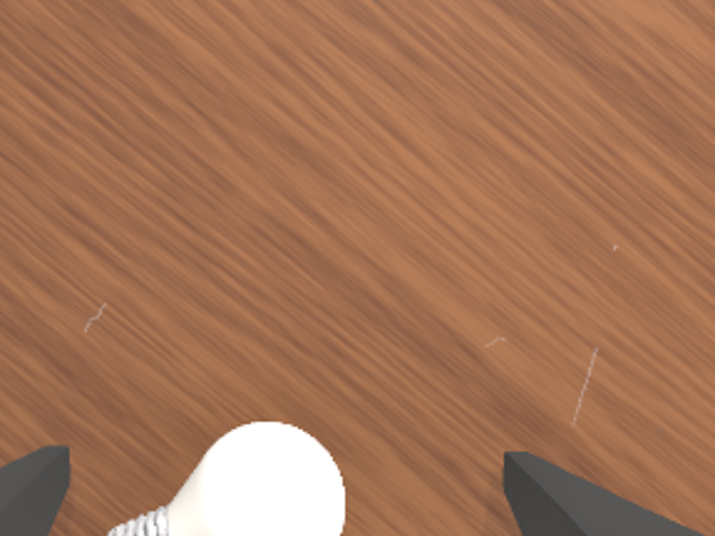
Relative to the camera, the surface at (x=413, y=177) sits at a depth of 0.162 metres.
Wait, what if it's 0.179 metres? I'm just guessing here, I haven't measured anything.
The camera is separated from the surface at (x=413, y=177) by 0.162 metres.
